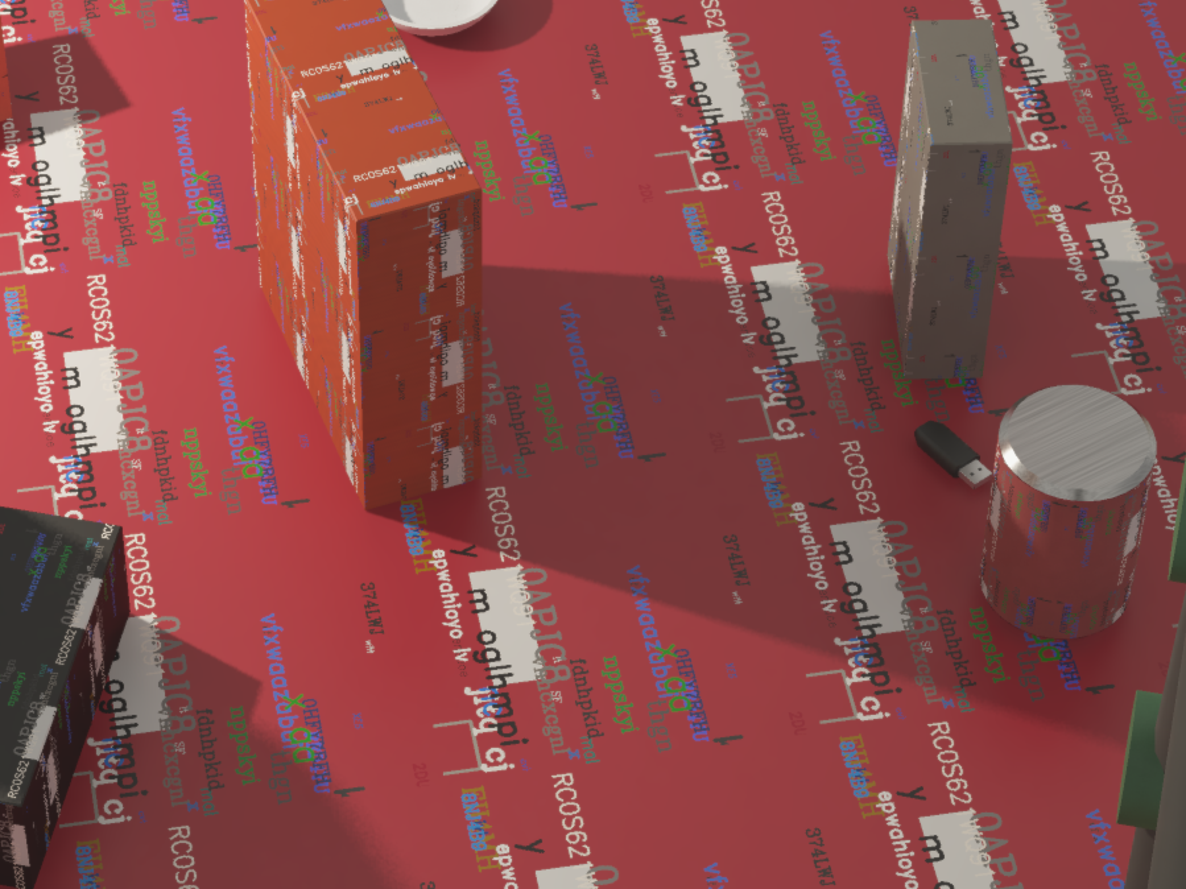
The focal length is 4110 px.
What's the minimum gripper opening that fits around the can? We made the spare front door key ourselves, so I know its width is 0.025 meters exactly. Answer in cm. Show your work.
Depth ≈ 194.5 cm
Edge pixels: (989, 498), (1142, 525)
Span in pixels = √((1142 - 989)² + (525 - 498)²) = 155 px
Physical span = depth · span in pixels / focal length = 194.5 · 155 / 4110 = 7.3 cm
